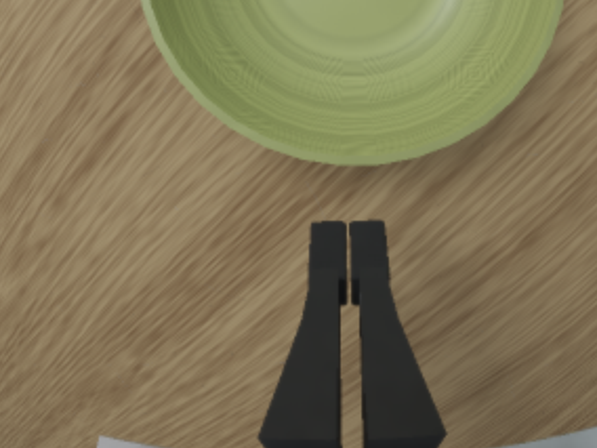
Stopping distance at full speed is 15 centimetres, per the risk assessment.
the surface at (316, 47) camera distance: 15.9 centimetres.
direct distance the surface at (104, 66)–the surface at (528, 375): 26.7 centimetres.
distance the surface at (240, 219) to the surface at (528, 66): 13 centimetres.
